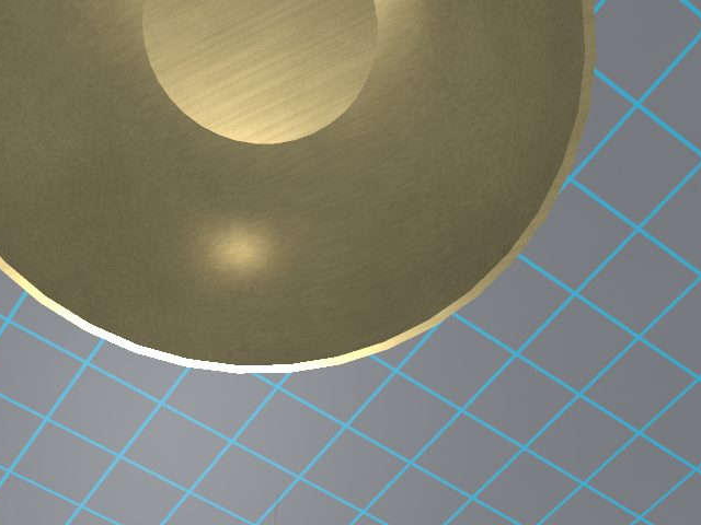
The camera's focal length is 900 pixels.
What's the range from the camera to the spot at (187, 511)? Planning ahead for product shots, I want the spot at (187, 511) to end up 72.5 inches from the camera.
15.6 inches

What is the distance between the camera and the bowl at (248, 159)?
12.3 inches

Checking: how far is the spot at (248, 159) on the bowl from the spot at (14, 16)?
3.4 inches

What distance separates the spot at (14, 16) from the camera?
10.6 inches

